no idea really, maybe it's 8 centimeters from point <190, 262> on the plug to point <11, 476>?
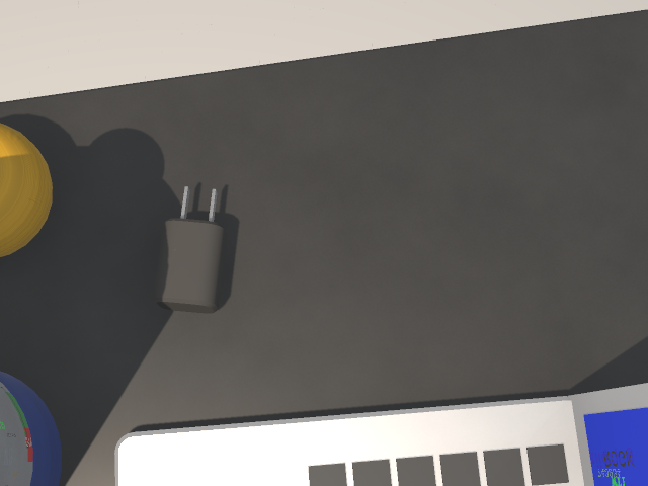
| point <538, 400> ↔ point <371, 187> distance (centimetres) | 12 |
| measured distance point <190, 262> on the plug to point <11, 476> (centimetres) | 11 |
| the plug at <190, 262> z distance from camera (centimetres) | 37 |
